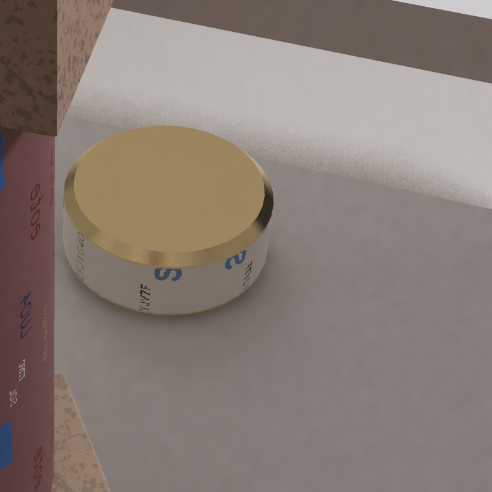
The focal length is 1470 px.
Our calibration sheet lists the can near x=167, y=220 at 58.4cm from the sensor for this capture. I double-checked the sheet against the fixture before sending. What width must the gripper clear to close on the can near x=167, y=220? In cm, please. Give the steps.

Depth = 58.4 cm, as given
Edges: (63, 220), (271, 220)
Size in the image = 271 − 63 = 208 px
True size = depth × size in the image / focal length = 58.4 × 208 / 1470 = 8.3 cm
